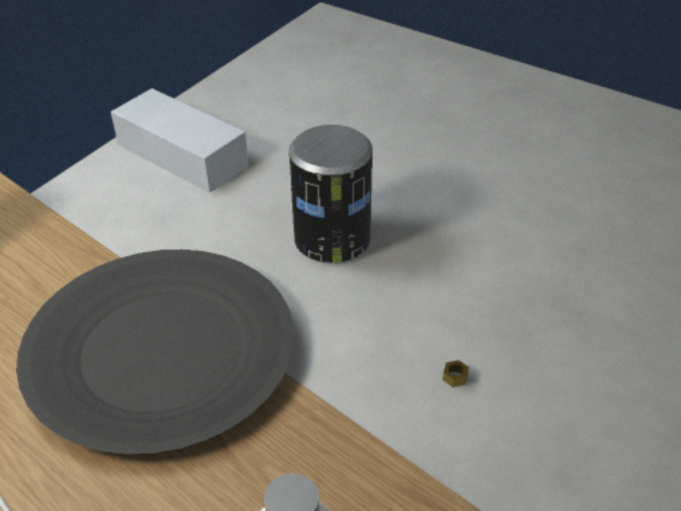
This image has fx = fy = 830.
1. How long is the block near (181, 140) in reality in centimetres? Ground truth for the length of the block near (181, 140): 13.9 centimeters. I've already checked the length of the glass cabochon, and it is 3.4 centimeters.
13.9 centimeters.
